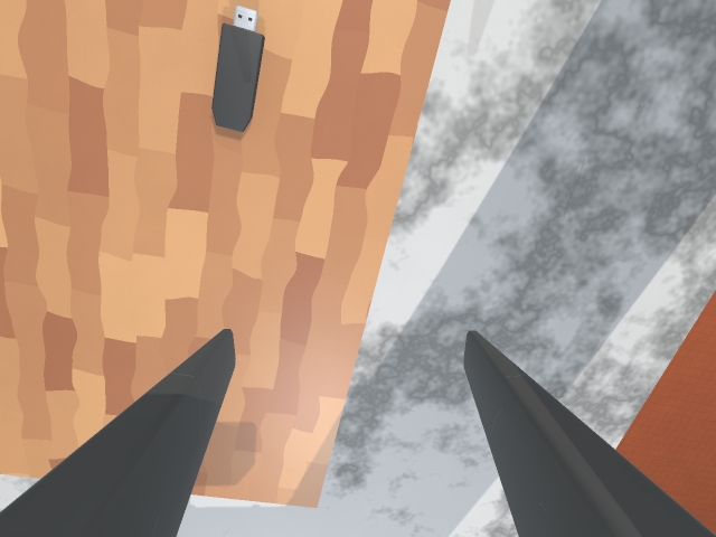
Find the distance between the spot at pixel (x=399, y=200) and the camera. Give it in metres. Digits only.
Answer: 0.19
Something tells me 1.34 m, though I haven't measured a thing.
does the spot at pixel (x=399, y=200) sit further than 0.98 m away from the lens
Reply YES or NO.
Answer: NO.
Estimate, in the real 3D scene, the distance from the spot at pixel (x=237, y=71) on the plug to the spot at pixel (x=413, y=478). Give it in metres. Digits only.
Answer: 0.24
